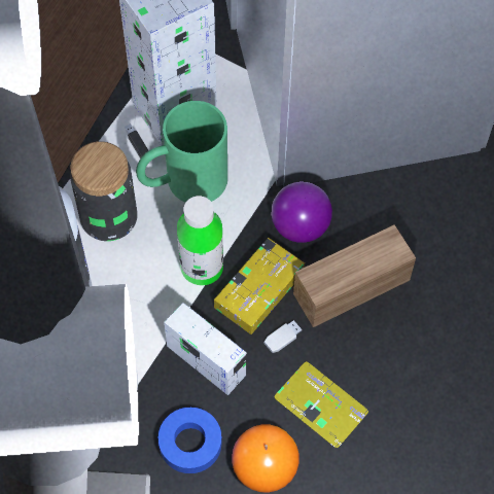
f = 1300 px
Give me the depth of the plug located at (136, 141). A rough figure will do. ~1.5 meters
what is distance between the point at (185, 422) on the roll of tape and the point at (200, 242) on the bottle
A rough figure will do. ~0.2 meters
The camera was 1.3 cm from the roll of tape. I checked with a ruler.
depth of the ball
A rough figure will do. ~1.4 meters
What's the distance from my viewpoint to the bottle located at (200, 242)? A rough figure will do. ~1.3 meters
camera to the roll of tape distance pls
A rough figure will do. It looks closer to 1.3 meters, so I'd double-check that 1.3 cm.
